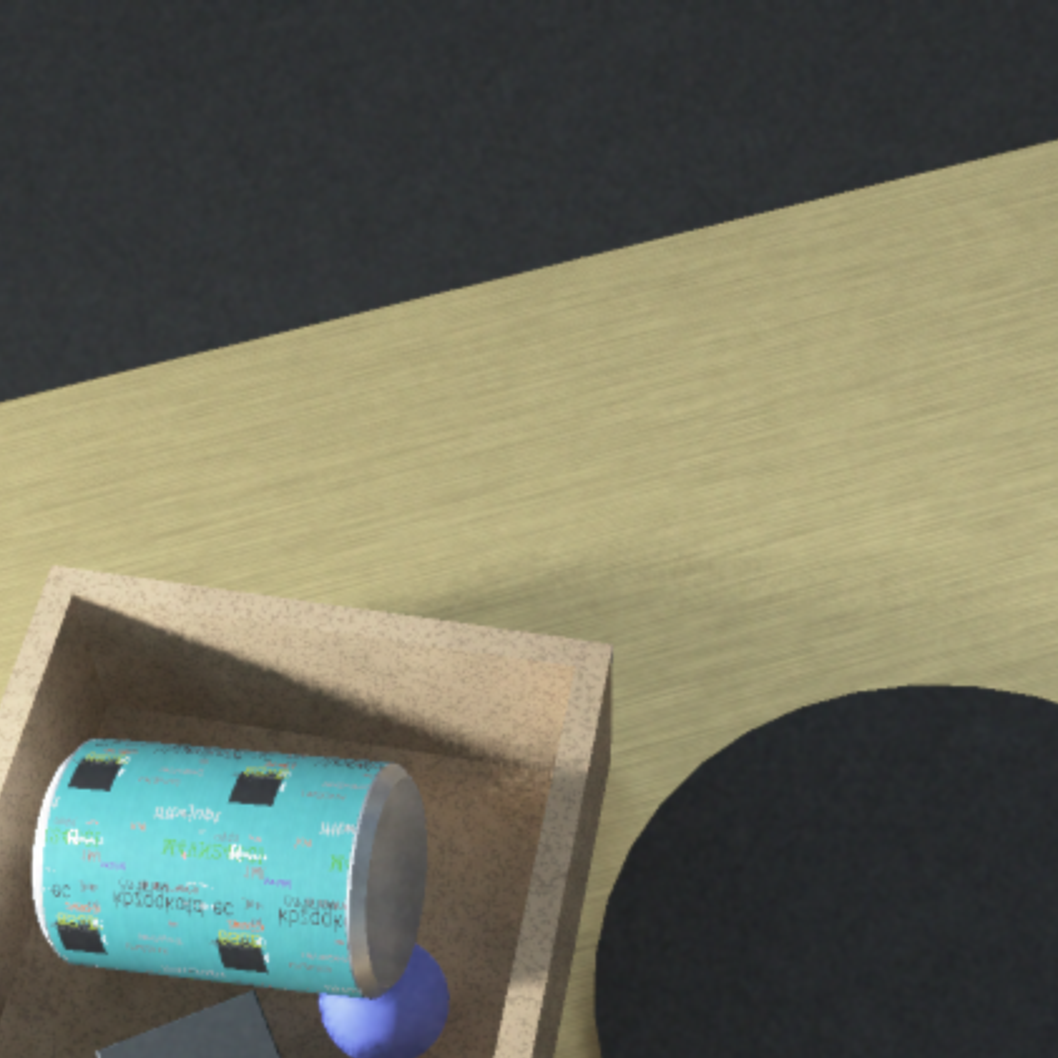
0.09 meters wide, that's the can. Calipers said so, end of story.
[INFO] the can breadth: 0.09 meters.
